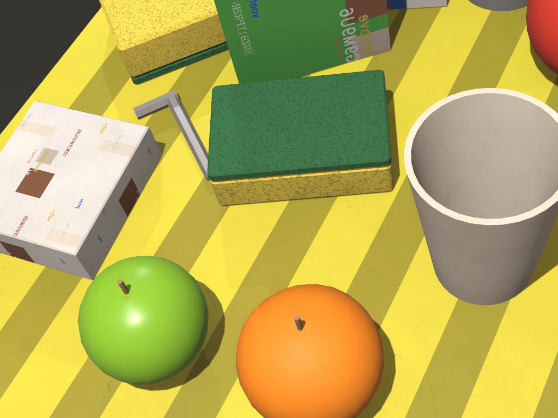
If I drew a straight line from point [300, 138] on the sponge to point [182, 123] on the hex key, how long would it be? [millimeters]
85
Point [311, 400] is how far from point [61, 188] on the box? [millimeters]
194
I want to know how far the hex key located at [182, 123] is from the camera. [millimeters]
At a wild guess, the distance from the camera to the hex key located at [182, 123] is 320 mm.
531
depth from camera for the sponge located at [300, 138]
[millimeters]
481
